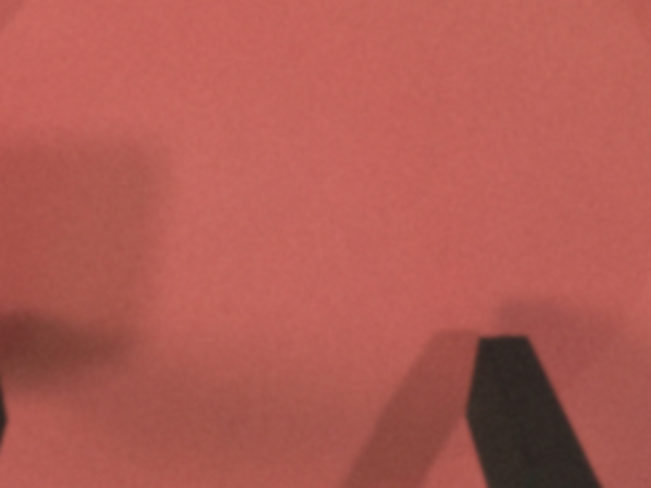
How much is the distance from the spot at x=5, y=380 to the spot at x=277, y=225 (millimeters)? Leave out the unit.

47

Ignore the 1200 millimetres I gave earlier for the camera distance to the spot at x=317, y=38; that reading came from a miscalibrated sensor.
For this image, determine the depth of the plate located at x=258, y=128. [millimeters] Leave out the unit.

111

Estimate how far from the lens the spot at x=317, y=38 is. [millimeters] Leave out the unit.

105

